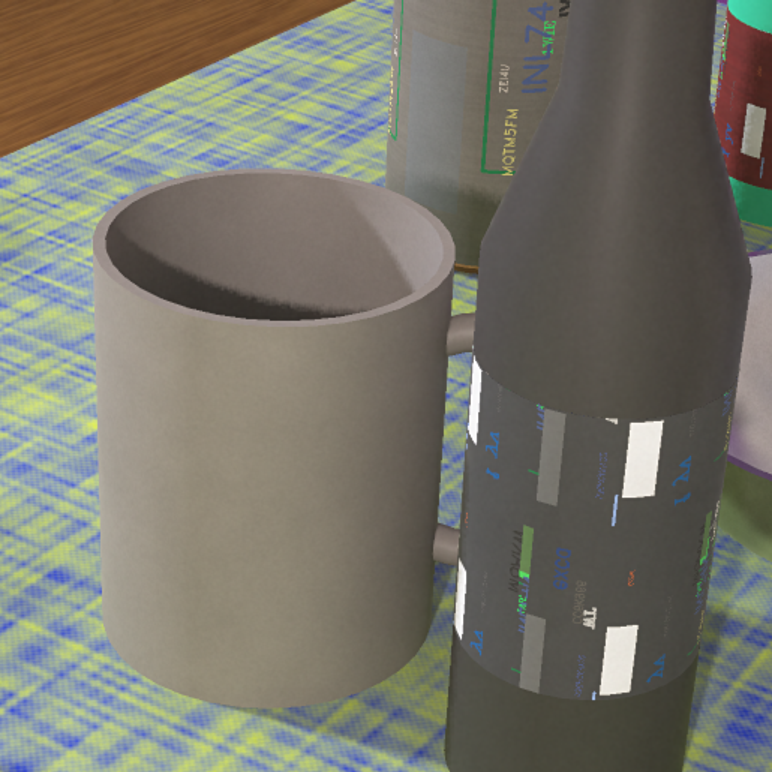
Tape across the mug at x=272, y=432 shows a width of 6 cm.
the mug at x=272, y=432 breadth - 6 cm
